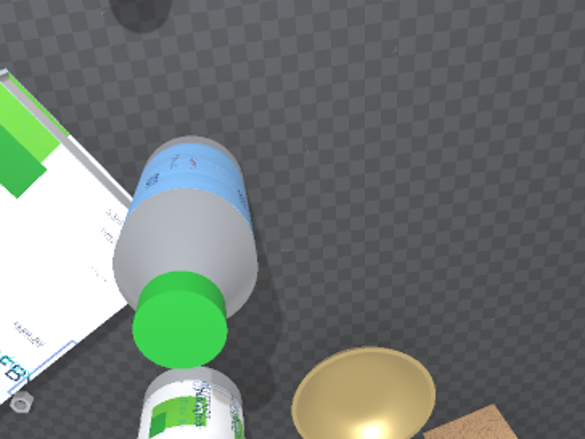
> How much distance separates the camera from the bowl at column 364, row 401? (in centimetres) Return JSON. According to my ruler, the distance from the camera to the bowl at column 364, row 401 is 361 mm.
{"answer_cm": 36.1}
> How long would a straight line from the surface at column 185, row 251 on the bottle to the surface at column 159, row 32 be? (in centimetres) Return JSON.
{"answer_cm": 13.4}
